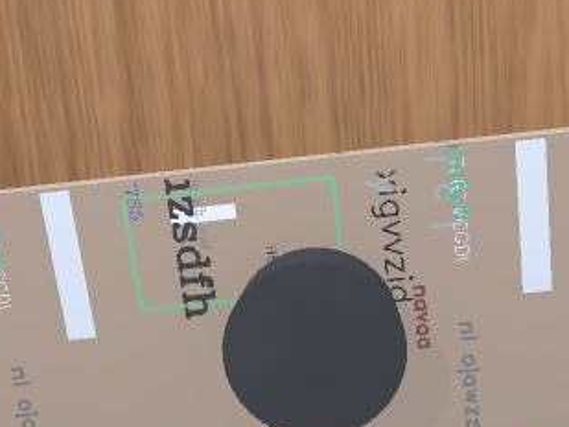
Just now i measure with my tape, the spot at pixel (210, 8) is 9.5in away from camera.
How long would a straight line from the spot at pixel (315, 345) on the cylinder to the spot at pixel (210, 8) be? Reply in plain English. Straight line: 5in.
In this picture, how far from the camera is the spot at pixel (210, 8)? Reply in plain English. Depth: 9.5in.
